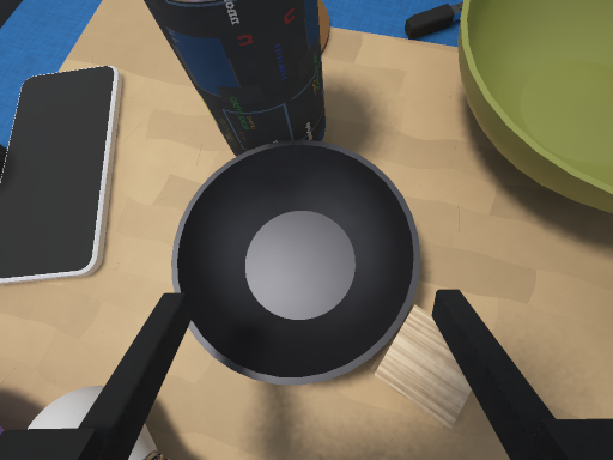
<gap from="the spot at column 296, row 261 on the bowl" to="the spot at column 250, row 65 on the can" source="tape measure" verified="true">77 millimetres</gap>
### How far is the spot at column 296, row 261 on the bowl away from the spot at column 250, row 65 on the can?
77 millimetres

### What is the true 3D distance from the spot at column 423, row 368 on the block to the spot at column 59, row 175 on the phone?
181 millimetres

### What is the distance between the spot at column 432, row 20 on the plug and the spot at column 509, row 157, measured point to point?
92 millimetres

